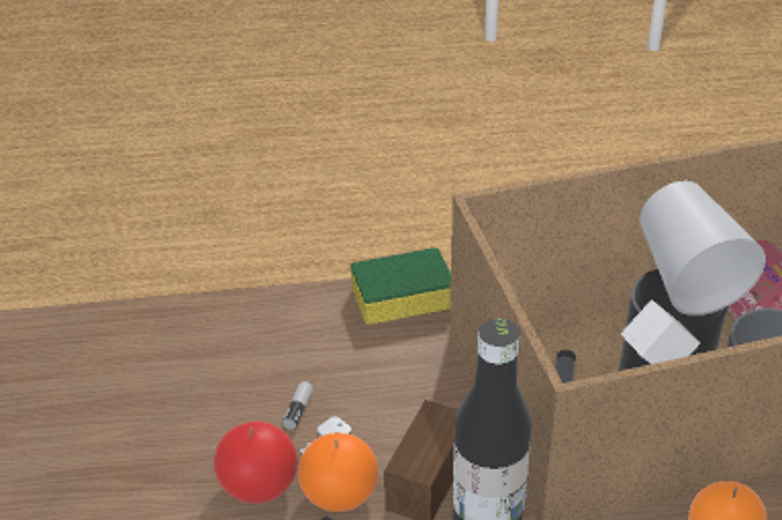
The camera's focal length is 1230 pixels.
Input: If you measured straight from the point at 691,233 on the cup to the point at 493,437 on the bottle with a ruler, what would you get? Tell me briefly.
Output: roughly 0.268 metres
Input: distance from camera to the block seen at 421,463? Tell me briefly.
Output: Depth: 1.035 metres.
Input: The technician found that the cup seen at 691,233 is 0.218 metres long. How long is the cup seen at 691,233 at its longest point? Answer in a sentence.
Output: The stated value is 0.218 metres.
